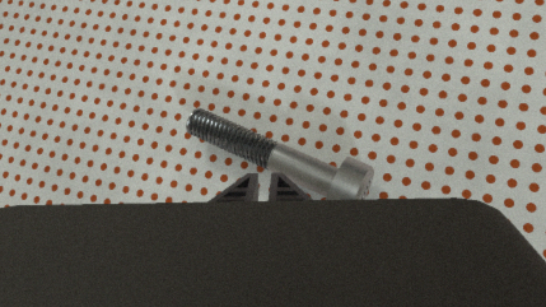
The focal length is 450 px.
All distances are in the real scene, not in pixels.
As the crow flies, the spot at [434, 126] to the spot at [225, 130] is 11 cm.
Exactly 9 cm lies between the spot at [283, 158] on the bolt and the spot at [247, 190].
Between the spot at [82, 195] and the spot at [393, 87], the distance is 19 cm.
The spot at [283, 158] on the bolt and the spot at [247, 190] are 9 cm apart.
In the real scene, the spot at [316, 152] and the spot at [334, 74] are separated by 4 cm, point to point.
